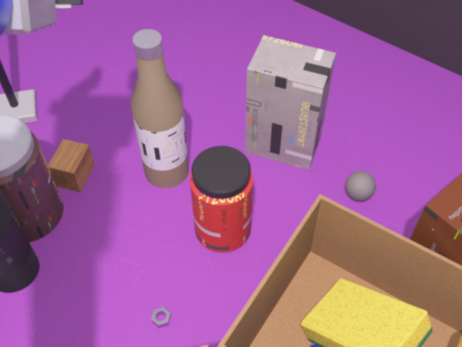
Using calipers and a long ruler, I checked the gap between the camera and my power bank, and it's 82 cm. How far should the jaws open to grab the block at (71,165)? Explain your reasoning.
Distance from the camera ≈ 78.9 cm
Edges: (53, 155), (89, 174)
Size in the image = √((89 - 53)² + (174 - 155)²) = 41 px
Focal length ≈ 610 px
Real size = distance from the camera × size in the image / focal length = 78.9 × 41 / 610 = 5.3 cm
